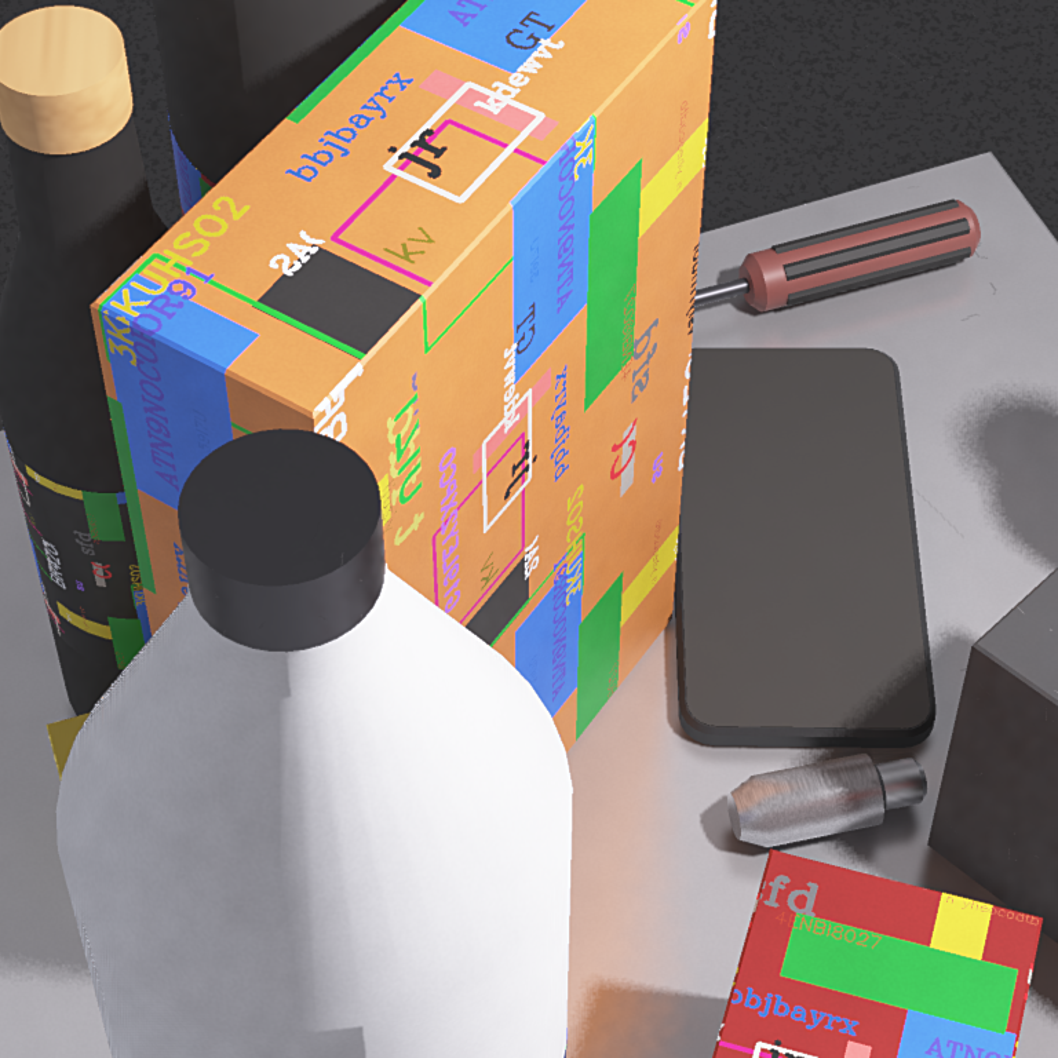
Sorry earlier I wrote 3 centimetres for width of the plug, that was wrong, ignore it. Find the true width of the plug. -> 1.9 centimetres
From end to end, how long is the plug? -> 5.4 centimetres
